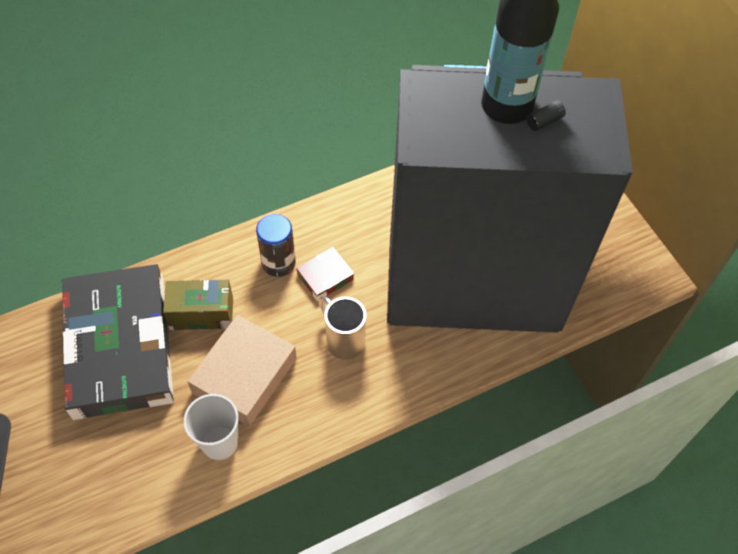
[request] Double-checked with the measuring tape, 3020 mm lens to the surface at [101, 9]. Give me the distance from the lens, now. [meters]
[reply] 3.02 m
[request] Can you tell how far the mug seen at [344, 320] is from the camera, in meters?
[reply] around 1.62 m
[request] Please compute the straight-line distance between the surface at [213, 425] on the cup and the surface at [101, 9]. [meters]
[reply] around 1.99 m
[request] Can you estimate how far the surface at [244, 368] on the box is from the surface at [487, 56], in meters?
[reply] around 1.76 m
